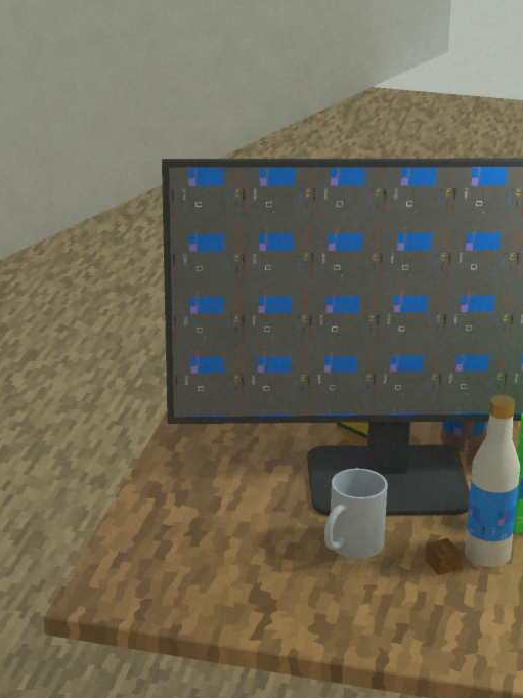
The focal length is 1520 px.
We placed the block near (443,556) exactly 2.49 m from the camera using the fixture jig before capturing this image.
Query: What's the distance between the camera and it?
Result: 2.49 m.
